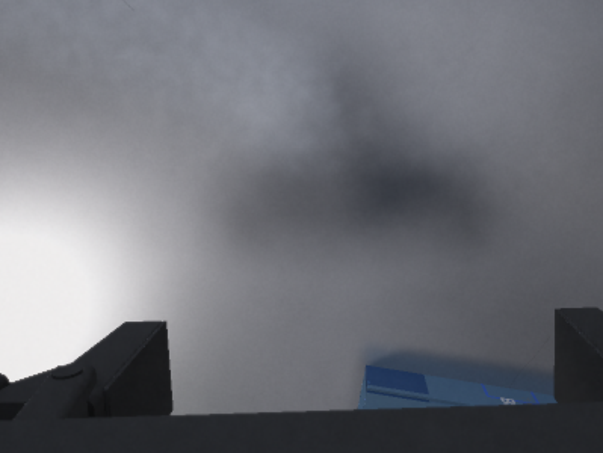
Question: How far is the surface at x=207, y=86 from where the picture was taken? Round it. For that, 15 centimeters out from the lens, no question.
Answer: 15 centimeters

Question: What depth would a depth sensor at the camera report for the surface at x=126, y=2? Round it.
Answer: Around 15 centimeters

